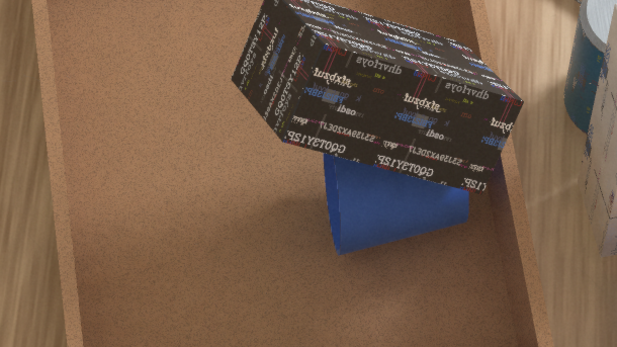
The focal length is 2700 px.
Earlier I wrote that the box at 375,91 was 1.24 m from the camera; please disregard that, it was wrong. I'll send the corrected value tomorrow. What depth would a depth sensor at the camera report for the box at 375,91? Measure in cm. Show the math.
True span ≈ 17.7 cm
Opposite edges: (241, 53), (509, 133)
Apparent span = √((509 − 241)² + (133 − 53)²) = 280 px
Depth = focal length × true span / apparent span = 2700 × 17.7 / 280 = 170.7 cm
